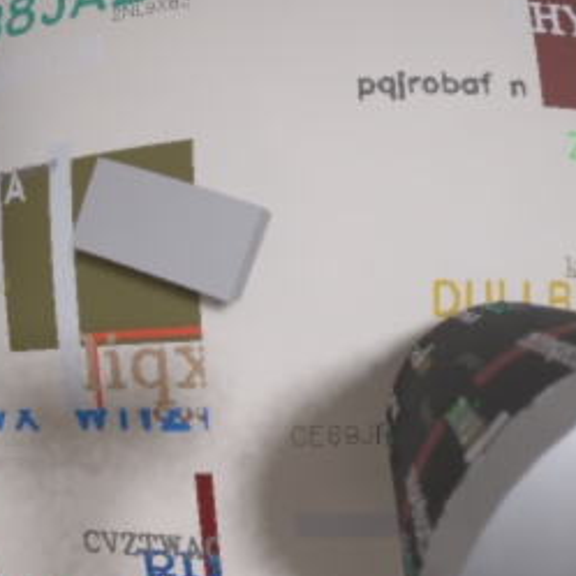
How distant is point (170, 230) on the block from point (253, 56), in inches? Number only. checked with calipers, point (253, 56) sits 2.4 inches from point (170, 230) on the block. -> 2.4
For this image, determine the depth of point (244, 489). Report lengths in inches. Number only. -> 6.6
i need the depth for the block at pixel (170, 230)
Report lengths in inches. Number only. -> 6
